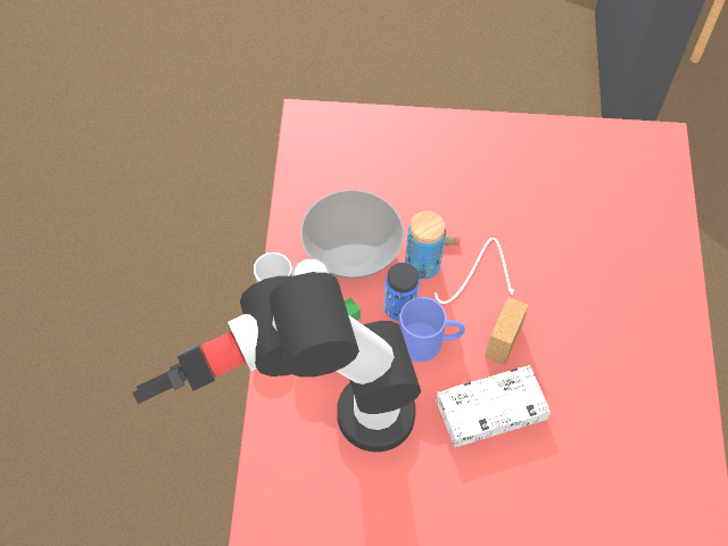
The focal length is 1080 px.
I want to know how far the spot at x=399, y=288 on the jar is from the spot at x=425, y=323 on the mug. 0.13 m.
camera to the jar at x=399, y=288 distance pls 1.89 m.
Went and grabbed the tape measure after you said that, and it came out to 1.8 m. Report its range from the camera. 1.8 m.
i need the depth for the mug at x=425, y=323 1.89 m.
